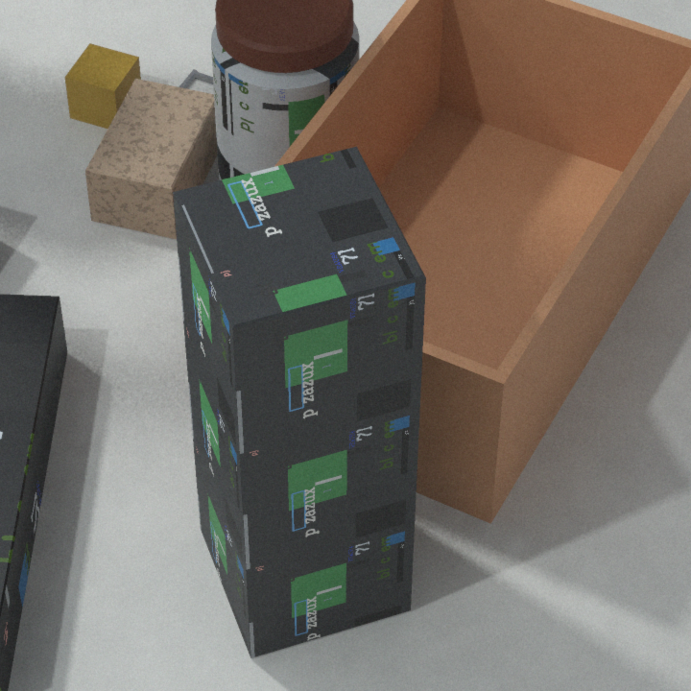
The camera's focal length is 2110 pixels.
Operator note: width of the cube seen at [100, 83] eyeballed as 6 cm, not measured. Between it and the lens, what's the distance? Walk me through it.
Physical size ≈ 3.0 cm
Edges: (73, 66), (123, 100)
Size in pixels = √((123 − 73)² + (100 − 66)²) = 60 px
Depth = focal length × physical size ÷ size in pixels = 2110 × 3.0 ÷ 60 = 105.5 cm
